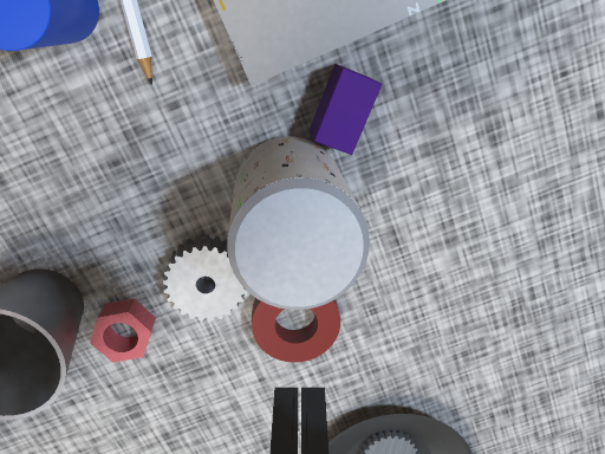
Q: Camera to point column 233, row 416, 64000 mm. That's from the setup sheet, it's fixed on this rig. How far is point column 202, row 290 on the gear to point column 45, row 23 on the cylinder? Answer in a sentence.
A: My estimate is 198 mm.
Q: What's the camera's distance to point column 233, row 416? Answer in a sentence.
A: About 445 mm, going by the photo. Is 64000 mm a typo?
